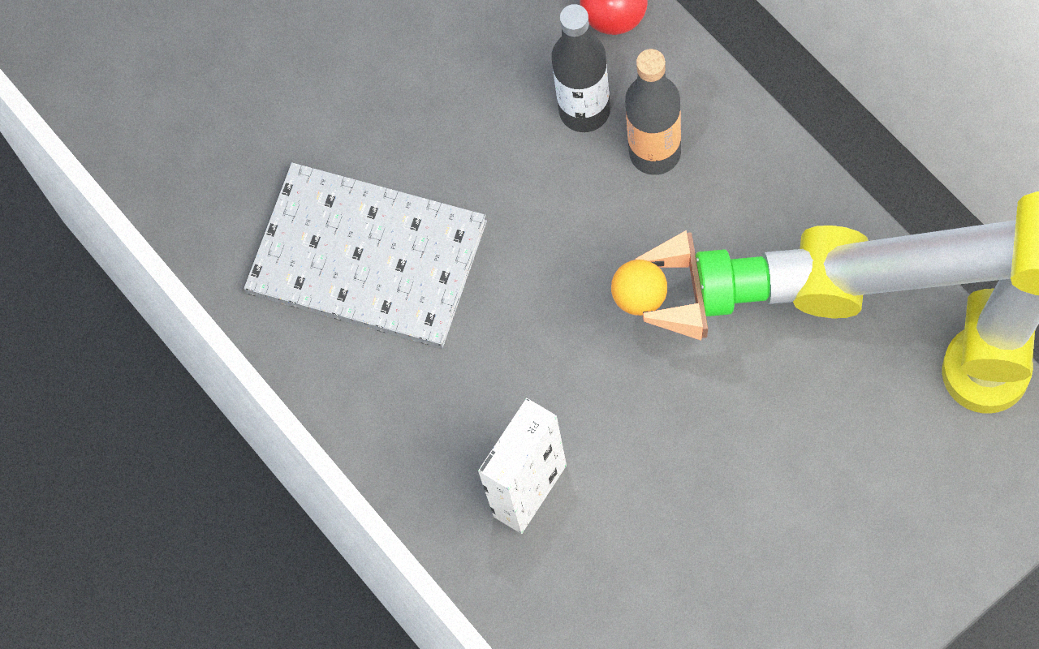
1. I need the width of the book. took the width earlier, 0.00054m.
Roughly 0.17m. The 0.00054m figure must have the wrong number or unit.
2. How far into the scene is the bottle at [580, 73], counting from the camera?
Approx. 2.49m
